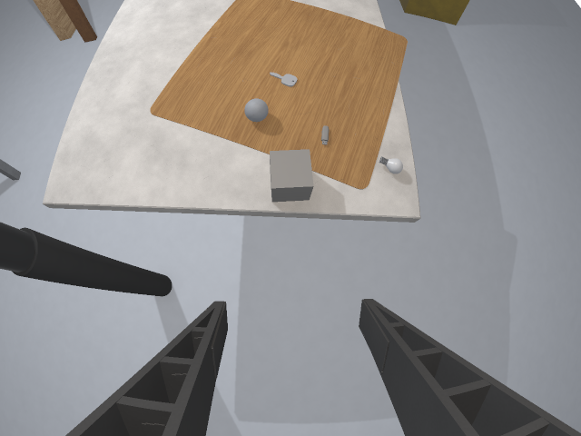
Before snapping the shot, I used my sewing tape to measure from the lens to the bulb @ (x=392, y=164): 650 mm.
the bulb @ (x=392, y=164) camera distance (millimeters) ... 650
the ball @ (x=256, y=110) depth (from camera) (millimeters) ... 648
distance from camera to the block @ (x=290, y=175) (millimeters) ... 576
